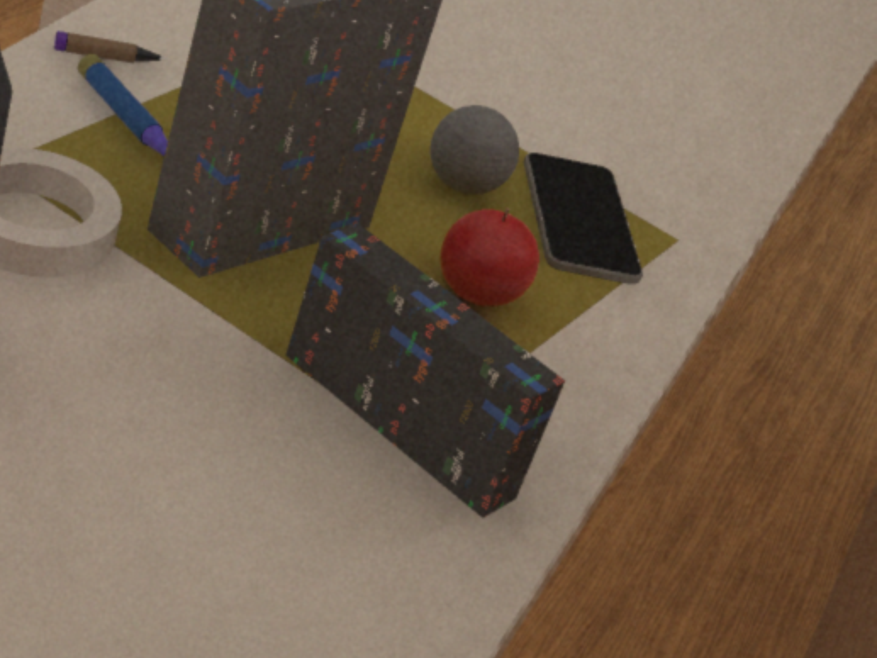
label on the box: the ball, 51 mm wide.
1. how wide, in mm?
51 mm
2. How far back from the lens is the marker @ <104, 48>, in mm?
1136 mm
